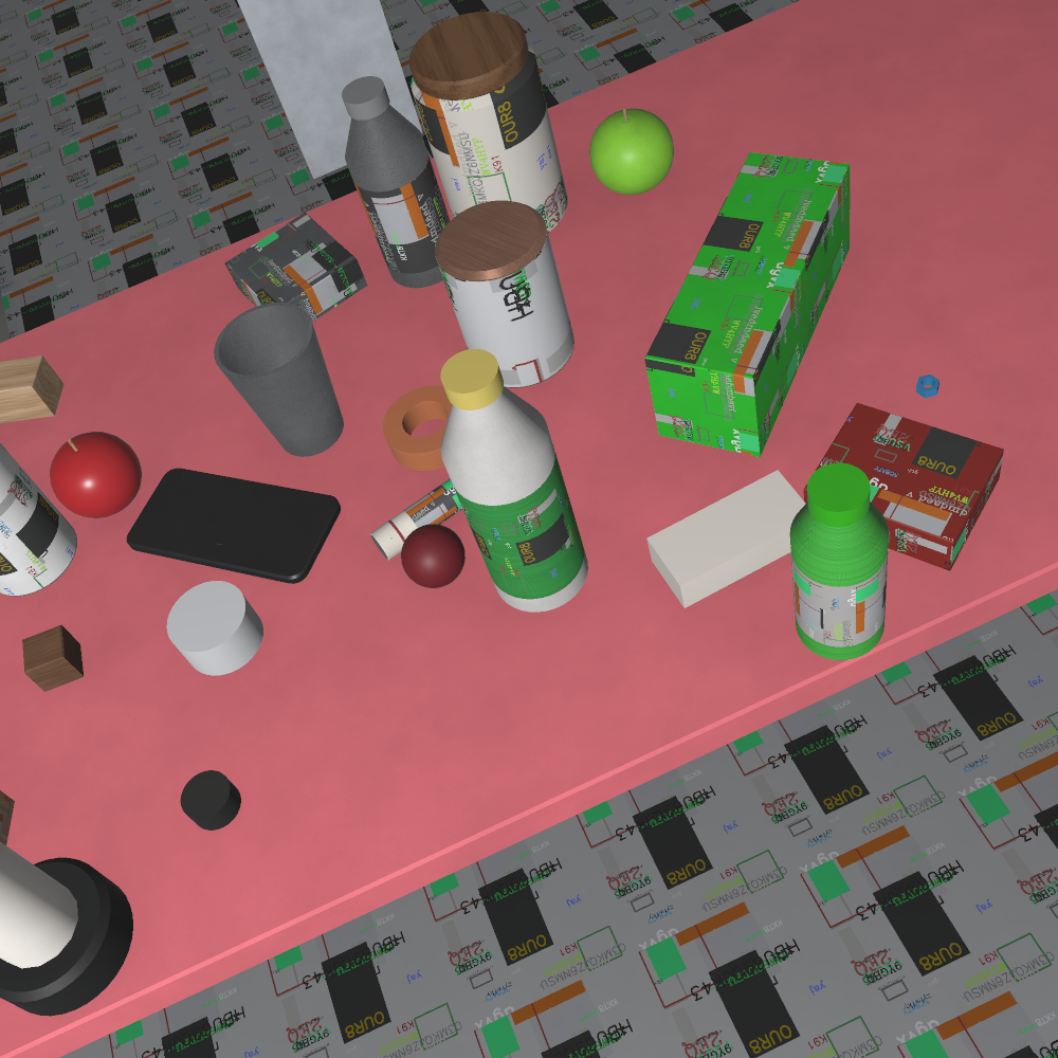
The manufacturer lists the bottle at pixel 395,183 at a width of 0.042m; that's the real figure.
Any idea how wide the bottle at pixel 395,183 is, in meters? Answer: 0.042m.
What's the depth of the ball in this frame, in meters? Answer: Approximately 0.578m.
